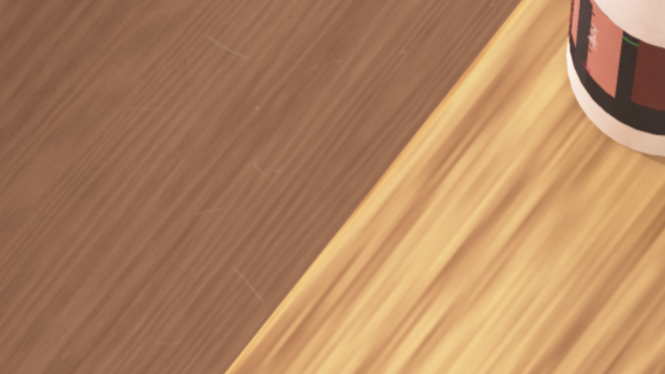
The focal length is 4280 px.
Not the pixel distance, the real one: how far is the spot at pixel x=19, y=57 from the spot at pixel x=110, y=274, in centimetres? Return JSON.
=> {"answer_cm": 9.5}
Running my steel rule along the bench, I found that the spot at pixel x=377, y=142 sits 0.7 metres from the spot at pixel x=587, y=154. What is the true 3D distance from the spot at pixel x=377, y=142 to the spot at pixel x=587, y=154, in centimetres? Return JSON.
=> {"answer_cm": 70}
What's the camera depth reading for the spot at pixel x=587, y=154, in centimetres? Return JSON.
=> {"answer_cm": 94.6}
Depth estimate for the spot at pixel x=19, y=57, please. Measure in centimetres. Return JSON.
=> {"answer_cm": 165.8}
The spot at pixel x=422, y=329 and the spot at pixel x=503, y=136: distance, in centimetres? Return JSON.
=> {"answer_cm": 4.7}
